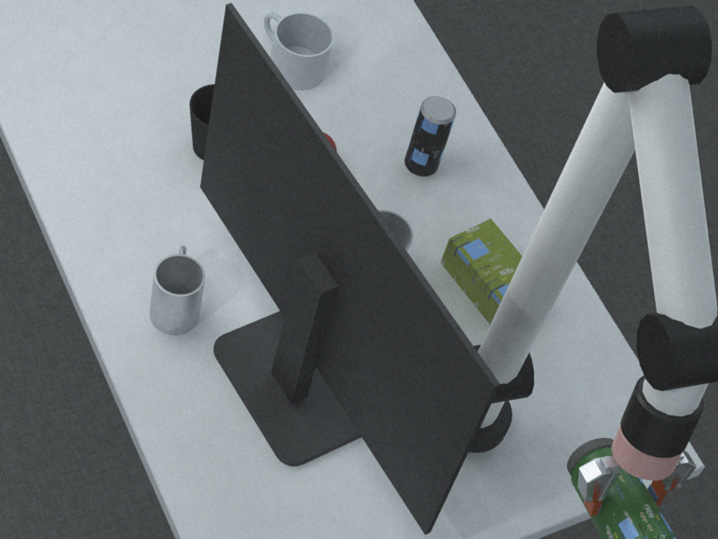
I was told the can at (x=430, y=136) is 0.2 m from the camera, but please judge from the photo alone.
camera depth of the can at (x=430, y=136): 2.3 m.
